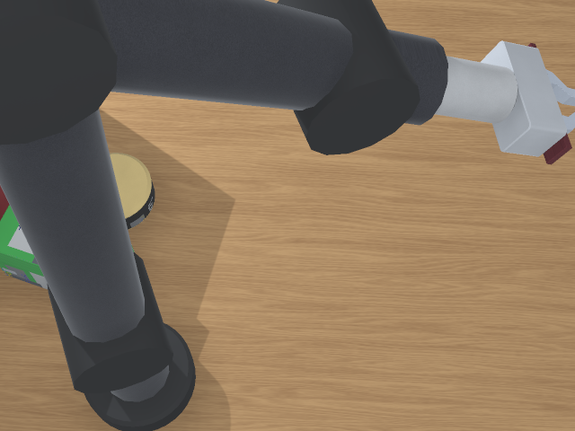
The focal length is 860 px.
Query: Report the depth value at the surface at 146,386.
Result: The camera sees the surface at 146,386 at a depth of 79.8 cm.
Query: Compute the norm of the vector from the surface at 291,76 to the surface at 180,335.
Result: Taking depth into account, the surface at 291,76 and the surface at 180,335 are 42 cm apart.
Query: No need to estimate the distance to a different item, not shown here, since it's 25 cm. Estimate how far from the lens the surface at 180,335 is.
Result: In camera coordinates, the surface at 180,335 has a depth of 86.2 cm.
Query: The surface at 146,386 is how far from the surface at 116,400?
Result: From the surface at 116,400 to the surface at 146,386 it is 5 cm.
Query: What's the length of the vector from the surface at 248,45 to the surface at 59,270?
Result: Measured in 3D, the distance from the surface at 248,45 to the surface at 59,270 is 19.7 cm.
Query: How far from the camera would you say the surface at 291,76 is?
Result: The surface at 291,76 has a depth from the camera of 51.1 cm.
